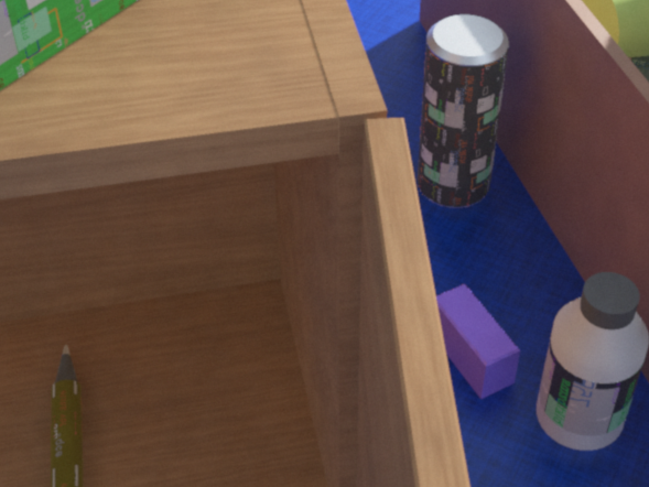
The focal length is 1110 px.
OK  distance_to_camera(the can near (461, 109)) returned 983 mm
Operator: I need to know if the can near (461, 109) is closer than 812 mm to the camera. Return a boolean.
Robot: False
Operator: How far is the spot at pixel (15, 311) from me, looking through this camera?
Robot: 951 mm
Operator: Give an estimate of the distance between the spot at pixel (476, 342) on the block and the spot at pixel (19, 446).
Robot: 365 mm
